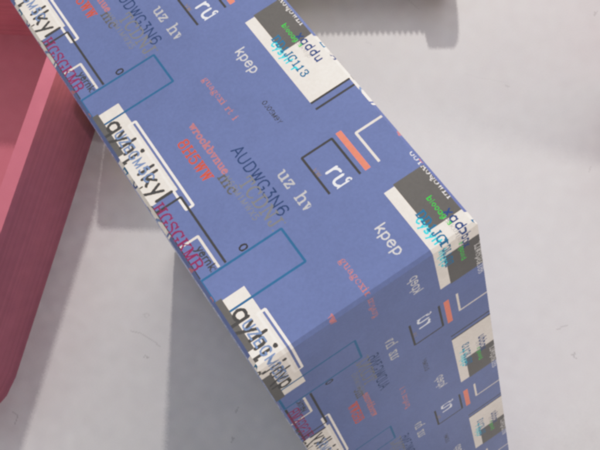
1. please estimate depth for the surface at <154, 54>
28.7 centimeters
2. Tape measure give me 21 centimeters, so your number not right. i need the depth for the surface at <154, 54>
21 centimeters
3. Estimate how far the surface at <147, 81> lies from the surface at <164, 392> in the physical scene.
15.7 centimeters
